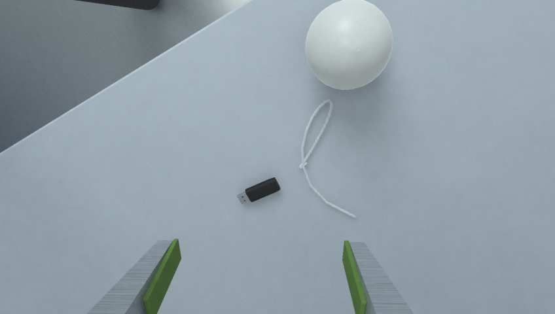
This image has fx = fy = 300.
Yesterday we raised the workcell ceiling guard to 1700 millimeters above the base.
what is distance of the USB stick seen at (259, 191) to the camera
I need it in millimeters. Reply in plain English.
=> The USB stick seen at (259, 191) has a depth from the camera of 348 millimeters.
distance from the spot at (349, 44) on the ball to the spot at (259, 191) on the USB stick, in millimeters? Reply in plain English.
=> The 3D distance between the spot at (349, 44) on the ball and the spot at (259, 191) on the USB stick comes to 188 millimeters.
